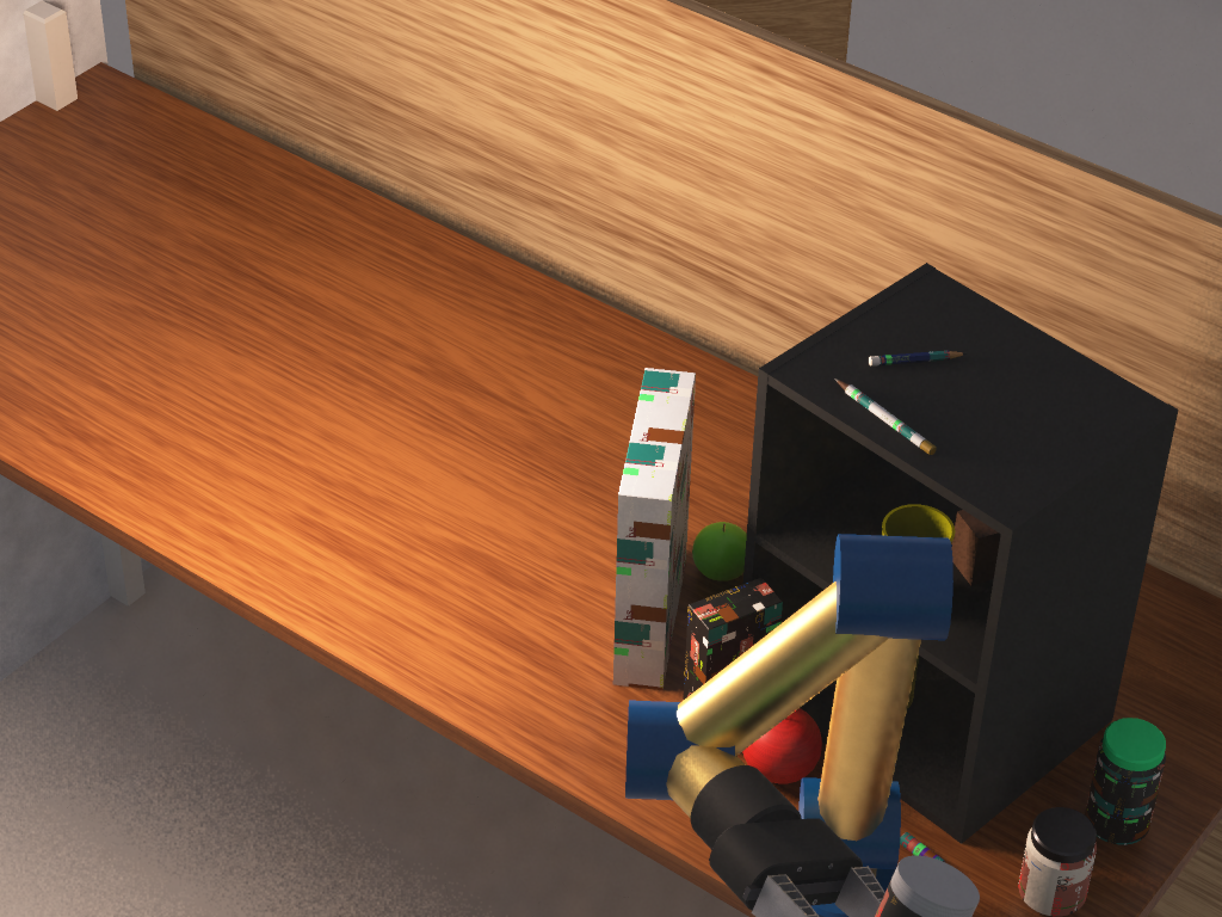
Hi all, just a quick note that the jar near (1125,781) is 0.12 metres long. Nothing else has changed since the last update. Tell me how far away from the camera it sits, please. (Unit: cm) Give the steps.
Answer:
Real span ≈ 12.0 cm (given)
Edges: (1112, 842), (1139, 719)
Apparent span = √((1139 − 1112)² + (842 − 719)²) = 126 px
Focal length ≈ 2620 px
Distance = focal length × real span ÷ apparent span = 2620 × 12.0 ÷ 126 = 249.5 cm
